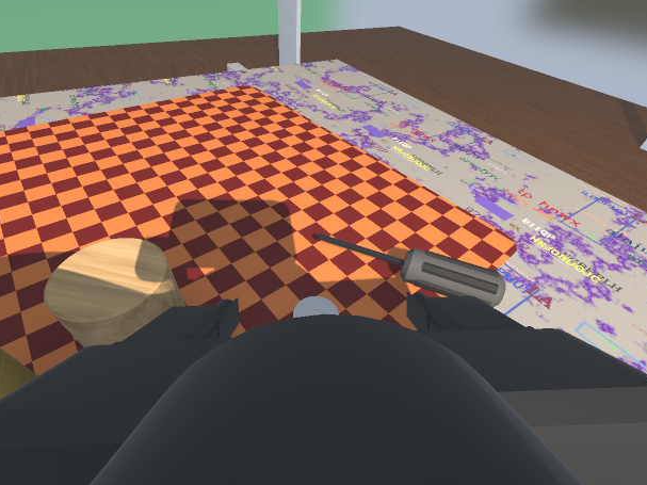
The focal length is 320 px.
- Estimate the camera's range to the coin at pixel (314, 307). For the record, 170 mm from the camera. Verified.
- It's 170 mm.
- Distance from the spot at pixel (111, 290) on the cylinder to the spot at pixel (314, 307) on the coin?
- 93 mm
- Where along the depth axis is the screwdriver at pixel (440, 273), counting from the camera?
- The camera is 171 mm from the screwdriver at pixel (440, 273).
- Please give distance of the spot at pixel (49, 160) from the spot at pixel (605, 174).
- I get 2835 mm.
